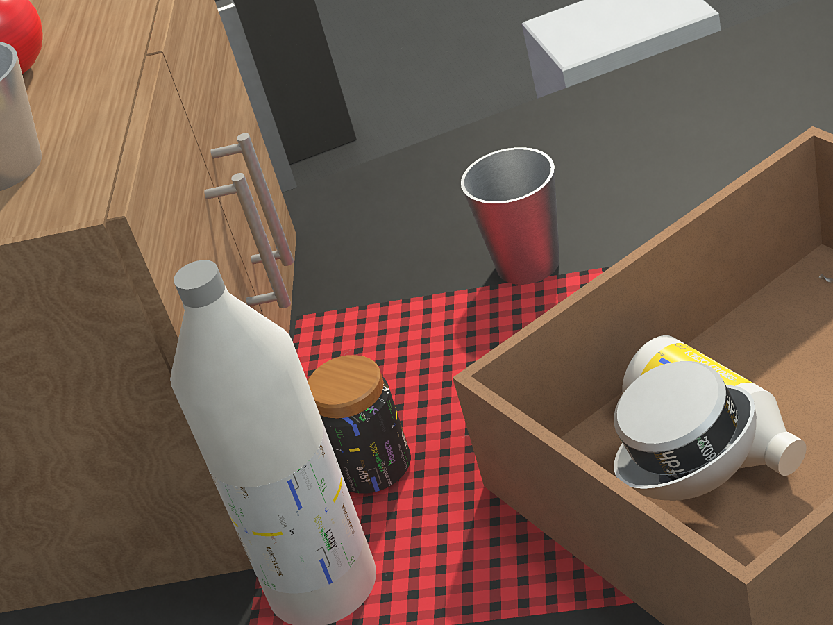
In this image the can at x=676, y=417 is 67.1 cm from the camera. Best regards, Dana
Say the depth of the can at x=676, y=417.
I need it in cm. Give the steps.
Distance ≈ 67.1 cm (as stated)
No estimate is needed, so the answer is 67.1 cm.
